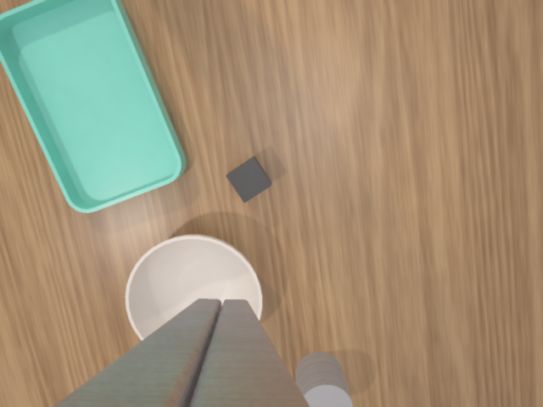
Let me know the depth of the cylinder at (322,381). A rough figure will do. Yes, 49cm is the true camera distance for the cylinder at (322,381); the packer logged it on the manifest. 49cm
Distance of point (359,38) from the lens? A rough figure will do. 48cm
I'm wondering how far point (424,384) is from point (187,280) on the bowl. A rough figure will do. 35cm
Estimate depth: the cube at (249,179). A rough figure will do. 47cm
